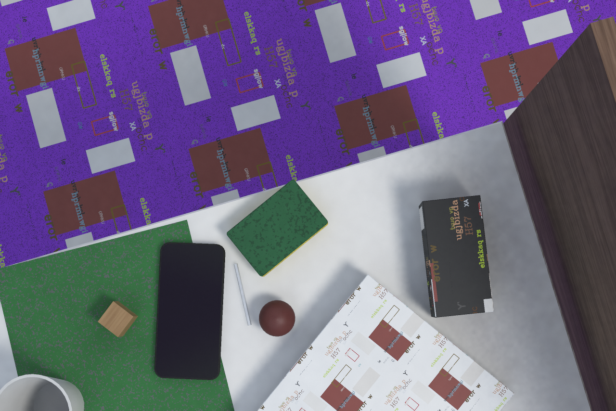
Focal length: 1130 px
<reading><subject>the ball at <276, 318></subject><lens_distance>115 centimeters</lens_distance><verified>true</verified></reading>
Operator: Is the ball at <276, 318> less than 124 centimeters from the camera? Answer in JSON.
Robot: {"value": true}
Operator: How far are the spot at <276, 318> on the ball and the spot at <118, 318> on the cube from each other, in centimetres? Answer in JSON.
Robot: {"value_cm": 16}
